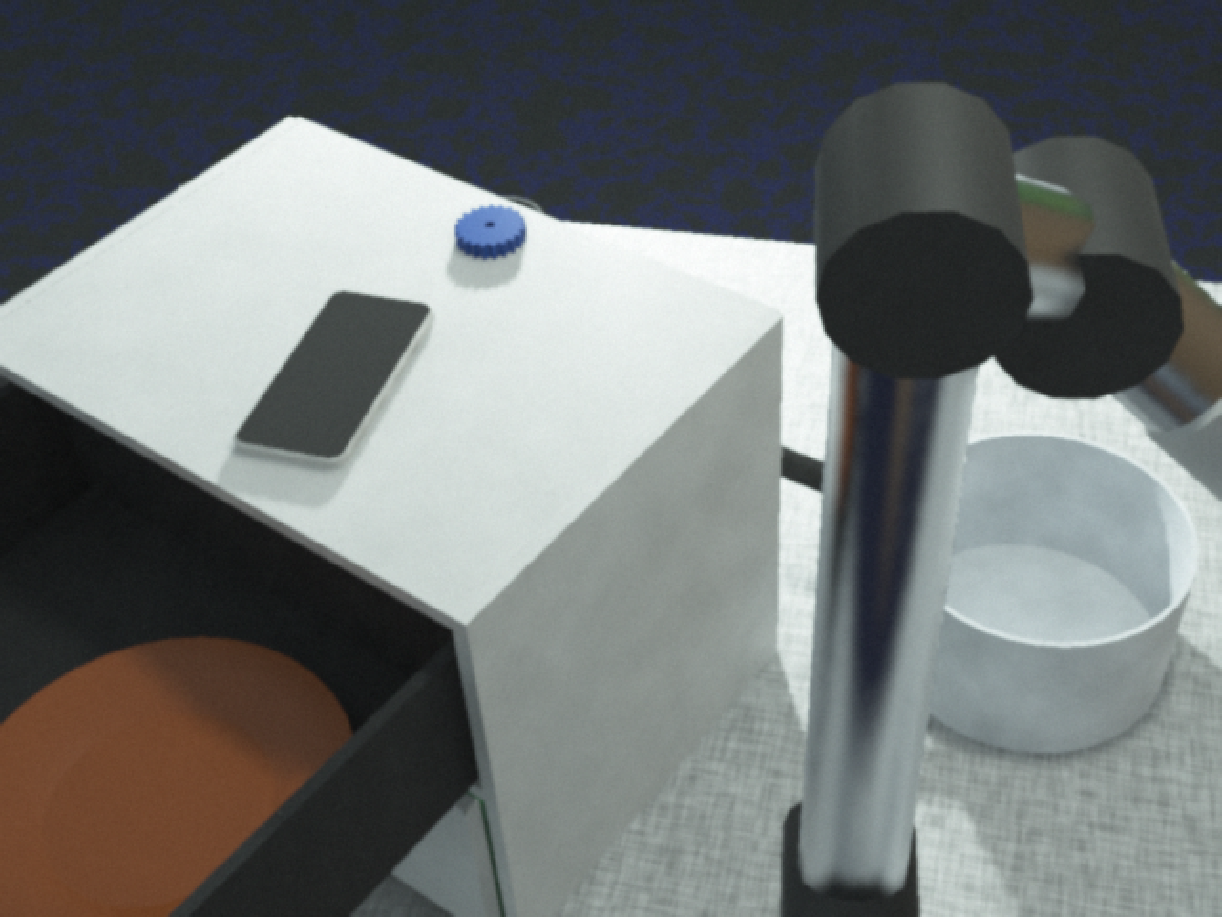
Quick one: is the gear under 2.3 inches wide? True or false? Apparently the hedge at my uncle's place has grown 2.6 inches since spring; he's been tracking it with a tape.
True

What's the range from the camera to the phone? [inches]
38.1 inches

